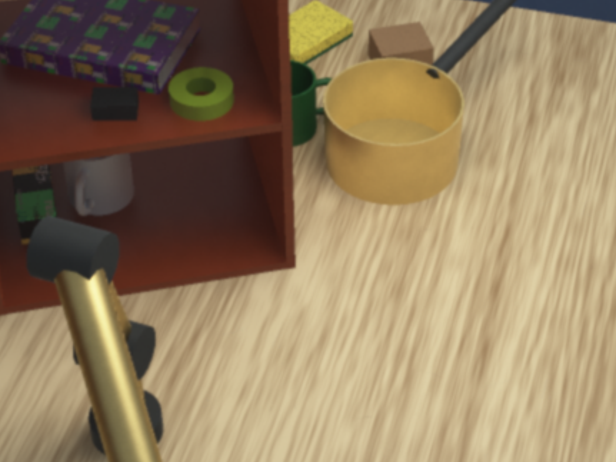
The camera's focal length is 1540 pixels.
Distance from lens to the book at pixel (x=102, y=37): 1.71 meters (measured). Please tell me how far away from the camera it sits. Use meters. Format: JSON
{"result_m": 1.71}

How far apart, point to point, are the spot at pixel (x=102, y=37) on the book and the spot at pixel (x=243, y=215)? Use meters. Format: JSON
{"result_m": 0.28}

